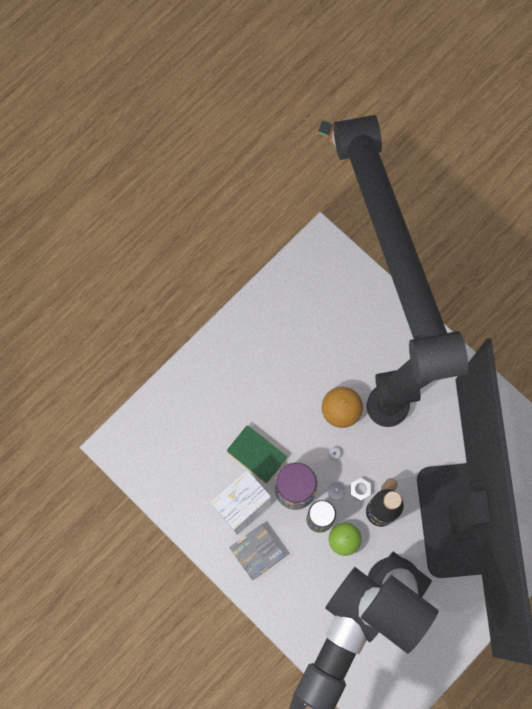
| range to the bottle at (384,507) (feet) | 6.4 |
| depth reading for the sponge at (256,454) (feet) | 7 |
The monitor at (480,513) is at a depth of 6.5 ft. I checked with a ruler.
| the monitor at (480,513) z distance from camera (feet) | 6.5 |
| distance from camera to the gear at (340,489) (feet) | 7.5 |
